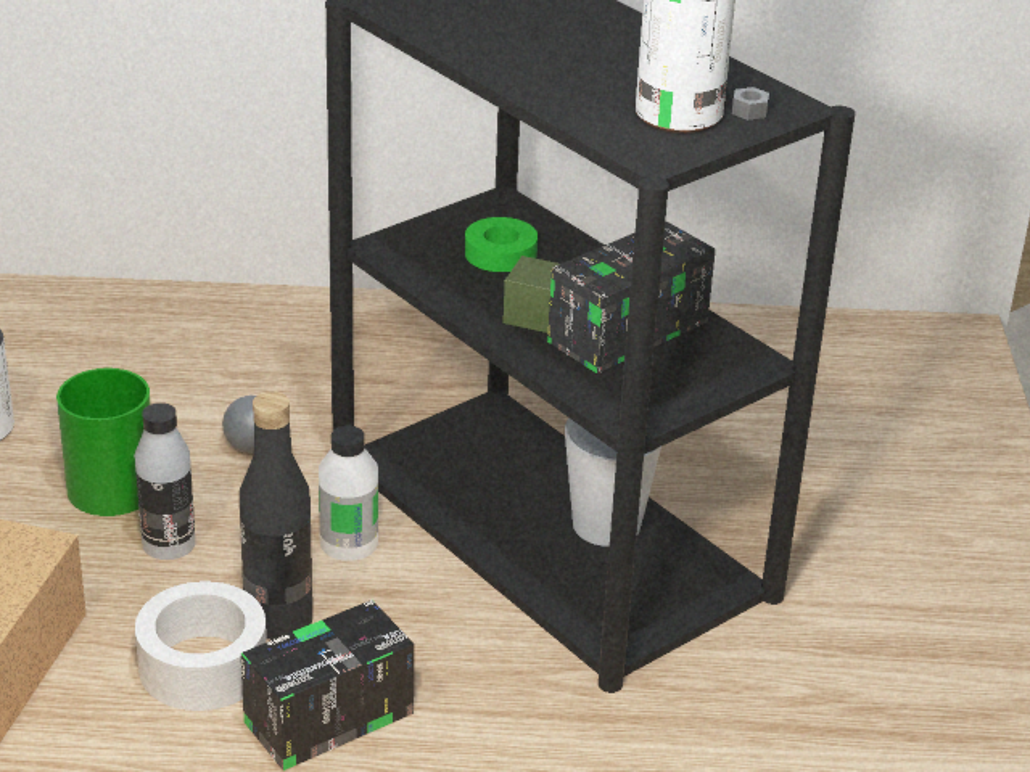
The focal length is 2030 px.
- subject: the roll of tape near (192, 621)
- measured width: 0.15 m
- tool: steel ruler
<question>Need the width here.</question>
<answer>0.15 m</answer>
